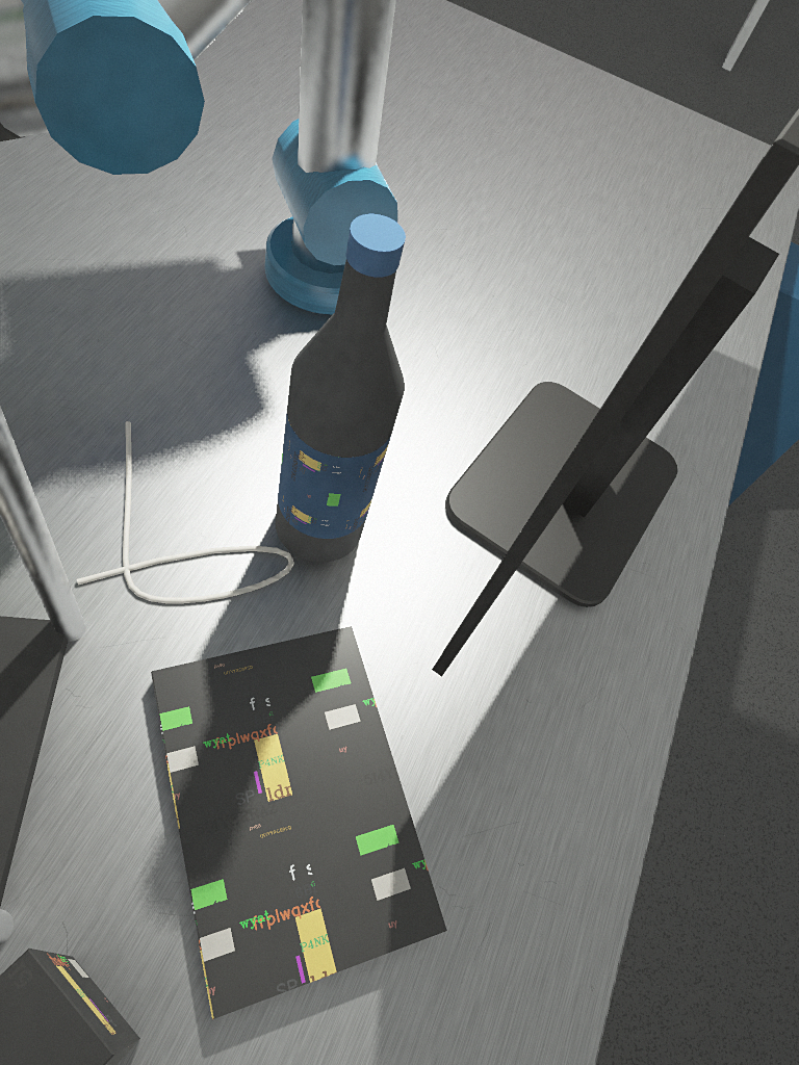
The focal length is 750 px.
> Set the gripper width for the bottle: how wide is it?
Roughly 7.3 cm.
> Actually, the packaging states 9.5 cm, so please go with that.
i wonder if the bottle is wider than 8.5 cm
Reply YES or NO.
YES.
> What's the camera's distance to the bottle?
Roughly 60.9 cm.
